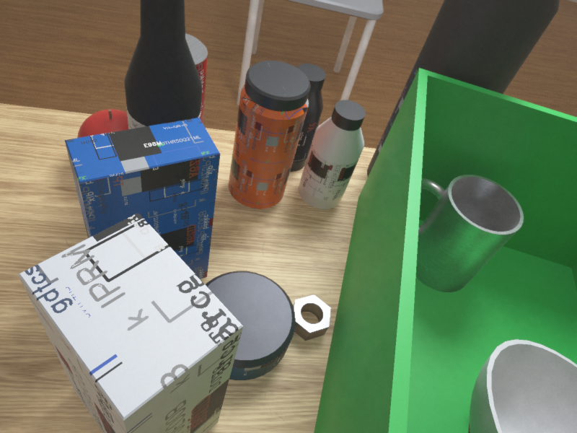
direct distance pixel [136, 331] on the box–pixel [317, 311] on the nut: 22.6 cm
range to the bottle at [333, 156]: 43.8 cm
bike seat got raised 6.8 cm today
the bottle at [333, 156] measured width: 4.9 cm
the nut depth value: 40.6 cm
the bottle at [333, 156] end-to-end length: 12.1 cm
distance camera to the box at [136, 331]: 20.4 cm
